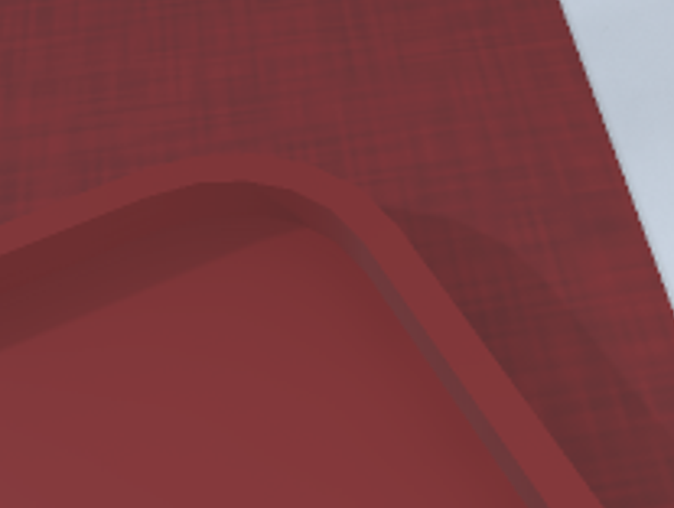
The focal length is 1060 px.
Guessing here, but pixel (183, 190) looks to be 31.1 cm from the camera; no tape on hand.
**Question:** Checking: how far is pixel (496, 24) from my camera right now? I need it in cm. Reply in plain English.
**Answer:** Roughly 26.7 cm.

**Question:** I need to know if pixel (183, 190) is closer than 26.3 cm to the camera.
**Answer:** Yes.

